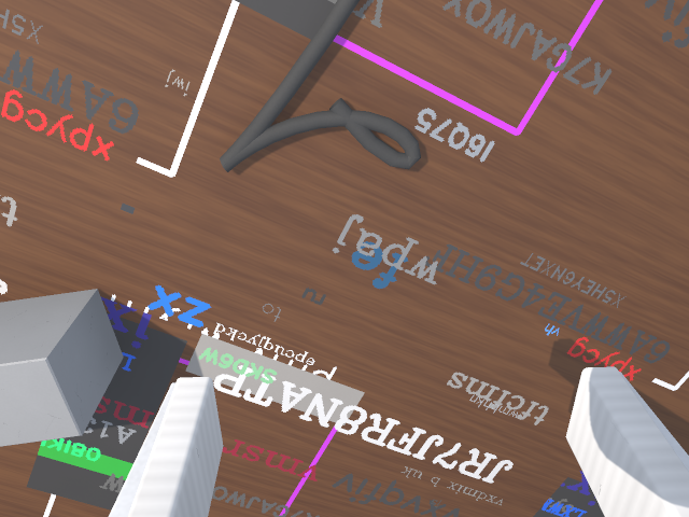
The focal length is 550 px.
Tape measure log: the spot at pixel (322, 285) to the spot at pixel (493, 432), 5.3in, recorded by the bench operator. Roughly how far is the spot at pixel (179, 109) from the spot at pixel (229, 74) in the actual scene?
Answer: 1in
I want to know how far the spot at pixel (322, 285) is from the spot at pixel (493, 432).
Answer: 5.3in
